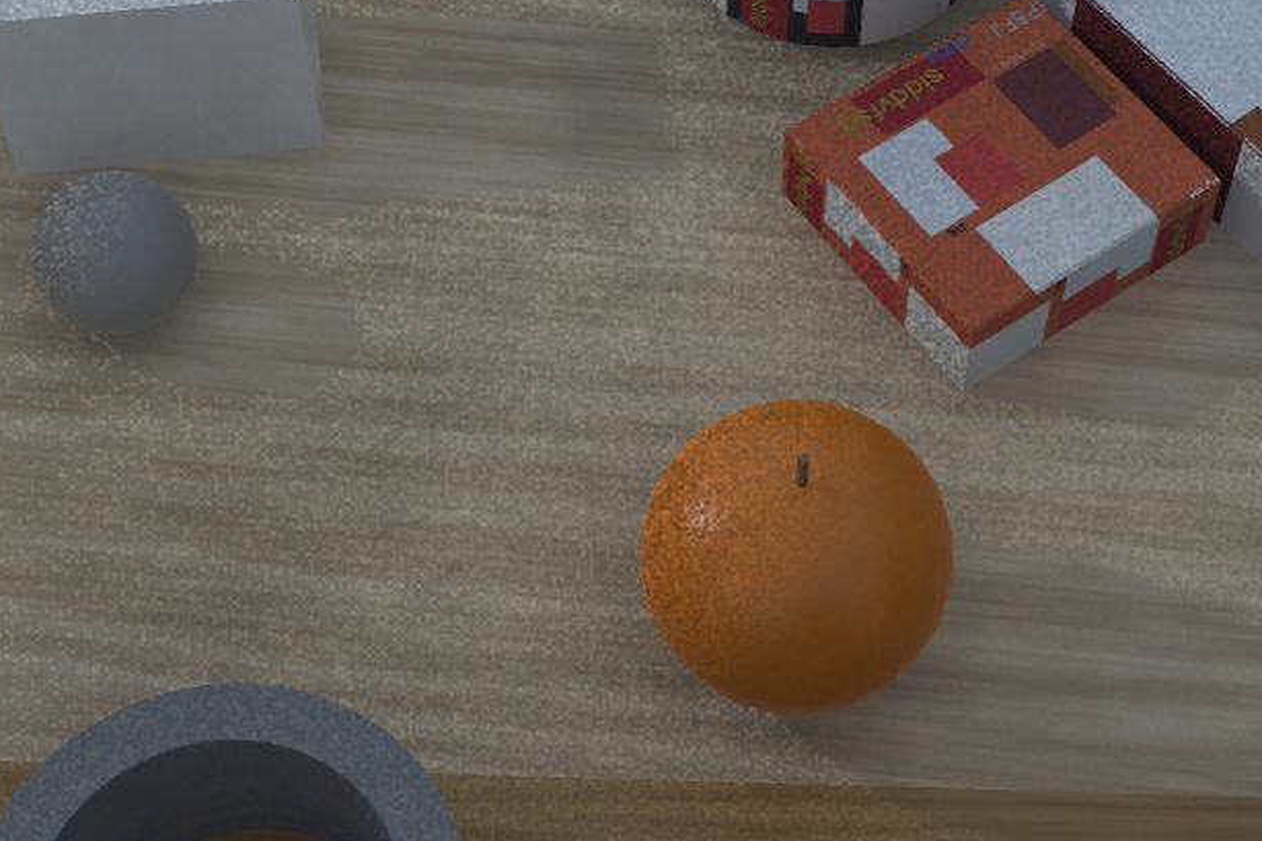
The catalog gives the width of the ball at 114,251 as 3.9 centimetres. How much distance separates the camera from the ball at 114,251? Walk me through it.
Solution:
Physical size ≈ 3.9 cm (as stated)
Edge pixels: (31, 252), (196, 252)
Apparent size = 196 - 31 = 165 px
Focal length ≈ 2660 px
Distance from the camera = focal length × physical size / apparent size = 2660 × 3.9 / 165 = 62.9 cm
